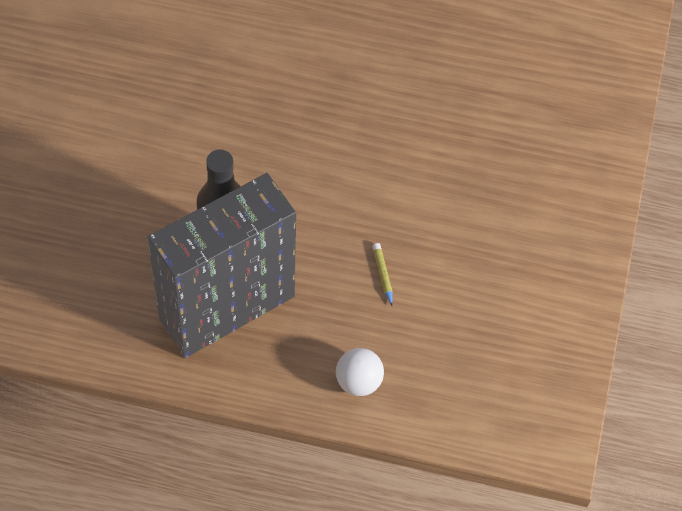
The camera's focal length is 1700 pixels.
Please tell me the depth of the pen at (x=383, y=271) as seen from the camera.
I'd say 210 cm.
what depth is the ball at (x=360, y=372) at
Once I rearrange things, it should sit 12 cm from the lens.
Looks like 199 cm.
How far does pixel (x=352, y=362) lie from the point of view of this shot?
Close to 199 cm.
